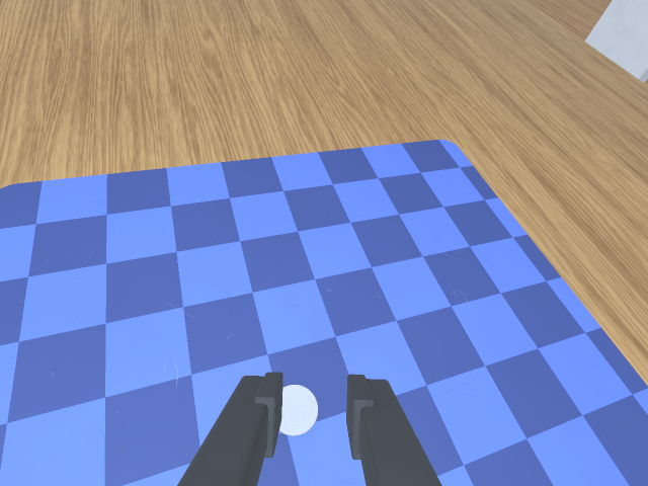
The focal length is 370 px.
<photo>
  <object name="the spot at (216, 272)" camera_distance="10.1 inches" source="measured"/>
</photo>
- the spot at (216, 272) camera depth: 10.1 inches.
